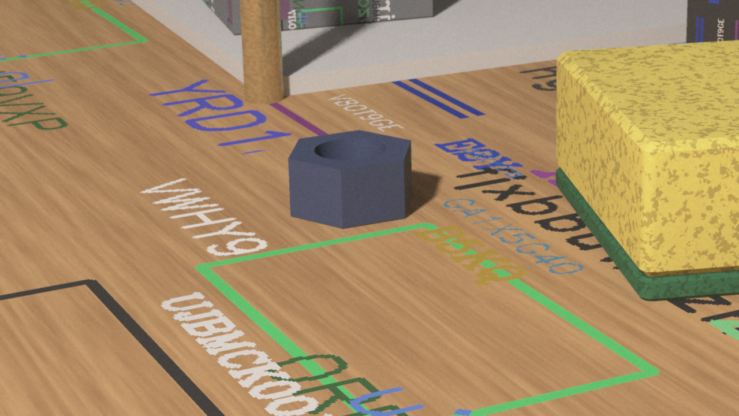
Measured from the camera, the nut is 51.2 centimetres away.
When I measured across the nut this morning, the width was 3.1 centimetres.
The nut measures 3.1 centimetres across.
